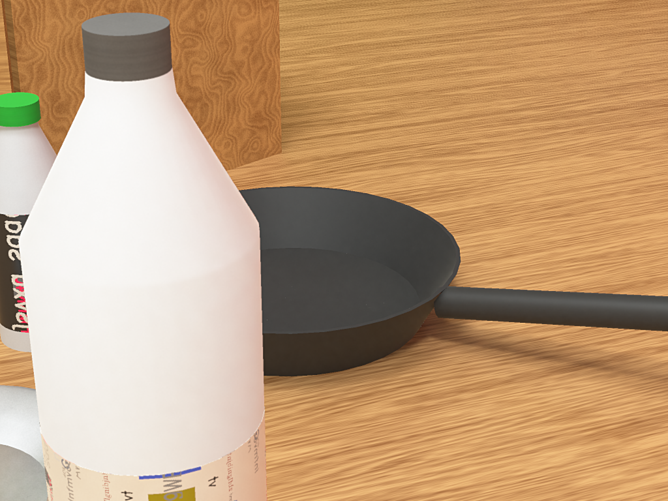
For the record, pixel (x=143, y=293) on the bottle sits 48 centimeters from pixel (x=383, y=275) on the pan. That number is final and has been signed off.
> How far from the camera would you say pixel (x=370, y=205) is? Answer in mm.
891 millimeters
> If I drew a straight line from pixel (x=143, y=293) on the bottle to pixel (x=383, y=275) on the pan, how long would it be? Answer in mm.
480 millimeters
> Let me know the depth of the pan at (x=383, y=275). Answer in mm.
862 millimeters
